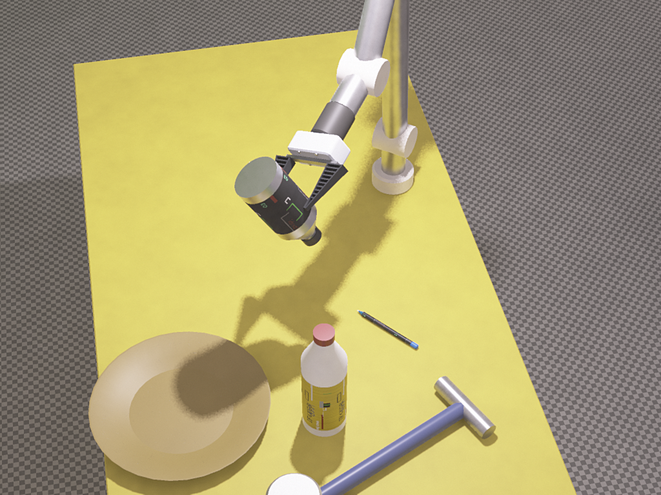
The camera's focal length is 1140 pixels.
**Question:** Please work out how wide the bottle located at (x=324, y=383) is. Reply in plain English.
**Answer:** The bottle located at (x=324, y=383) has a width of 0.06 metres.

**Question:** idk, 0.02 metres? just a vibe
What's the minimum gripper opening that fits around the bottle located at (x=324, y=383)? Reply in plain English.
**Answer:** The bottle located at (x=324, y=383) has a width of 0.06 metres.

